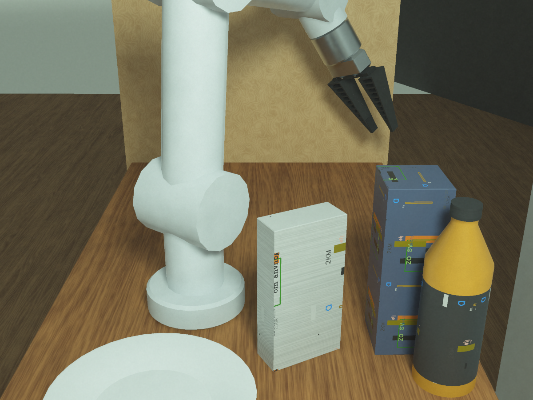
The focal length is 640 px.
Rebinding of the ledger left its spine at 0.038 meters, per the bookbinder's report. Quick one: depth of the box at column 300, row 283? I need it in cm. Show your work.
Physical size: about 9.6 cm
Edge pixels: (257, 286), (343, 286)
Apparent size = 343 - 257 = 86 px
Depth = focal length * physical size / apparent size = 640 * 9.6 / 86 = 71.4 cm
